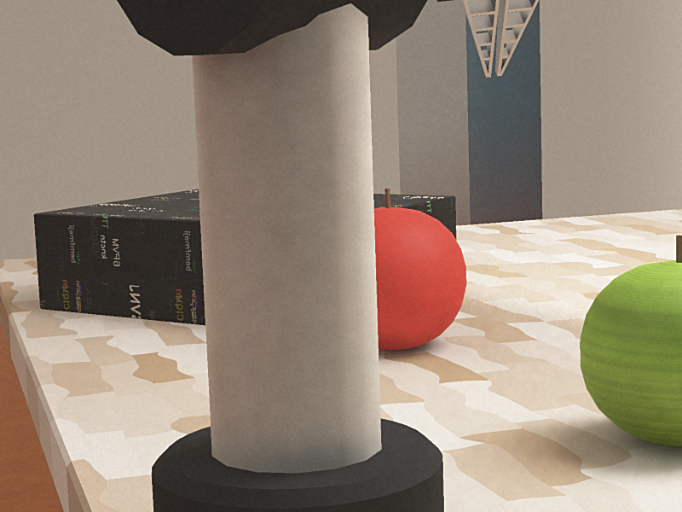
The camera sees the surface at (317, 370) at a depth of 0.364 meters.
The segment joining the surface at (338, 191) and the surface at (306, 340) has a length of 0.041 meters.
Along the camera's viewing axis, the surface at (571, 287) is 0.852 meters out.
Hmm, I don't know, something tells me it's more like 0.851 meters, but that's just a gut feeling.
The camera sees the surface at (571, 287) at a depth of 0.852 meters.
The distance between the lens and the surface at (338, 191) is 0.361 meters.
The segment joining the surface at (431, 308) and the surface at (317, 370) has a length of 0.294 meters.
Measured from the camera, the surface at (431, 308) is 0.654 meters away.
